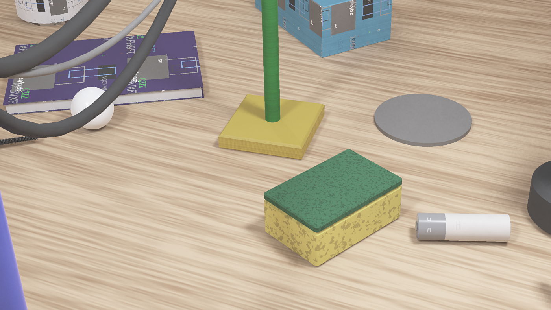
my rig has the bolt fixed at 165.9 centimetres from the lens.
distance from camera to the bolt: 165.9 centimetres
